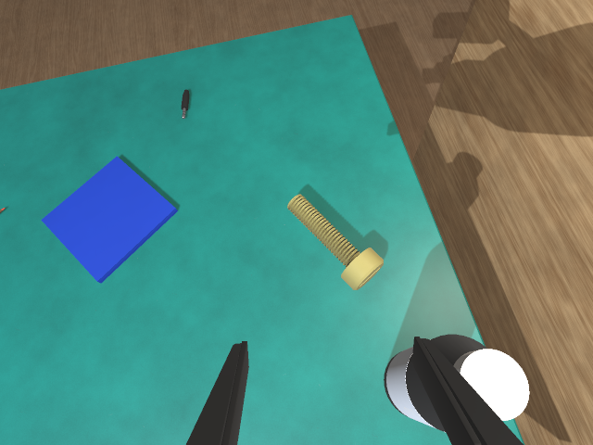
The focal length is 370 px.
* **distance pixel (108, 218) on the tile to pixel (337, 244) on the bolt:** 23.9 cm.
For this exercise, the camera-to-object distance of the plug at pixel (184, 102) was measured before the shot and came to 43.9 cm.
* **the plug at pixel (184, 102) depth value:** 43.9 cm.
